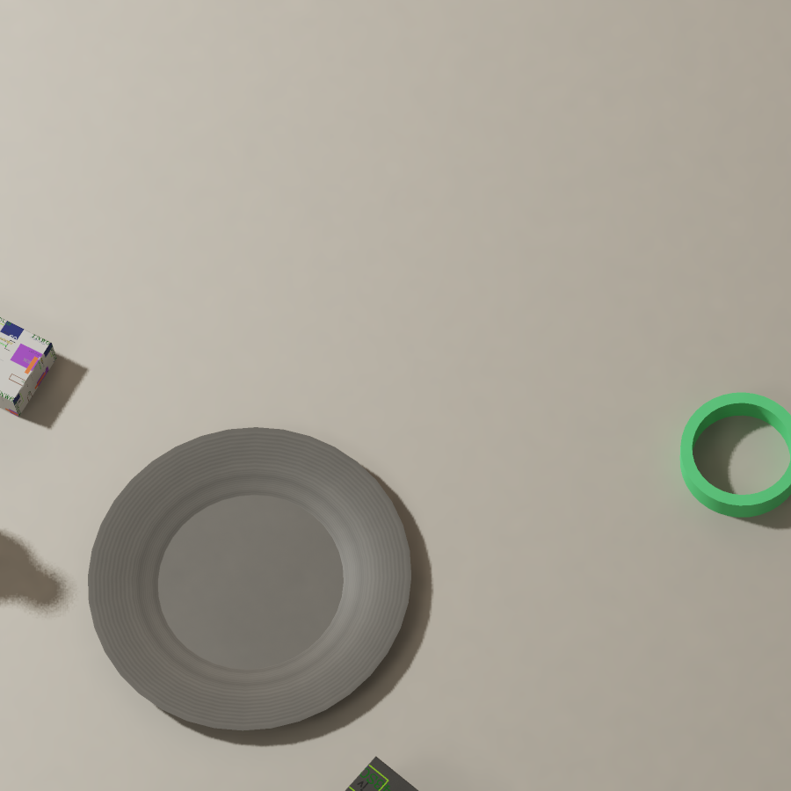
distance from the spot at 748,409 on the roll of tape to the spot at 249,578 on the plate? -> 0.4 m.
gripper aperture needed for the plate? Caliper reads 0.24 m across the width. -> 0.24 m.
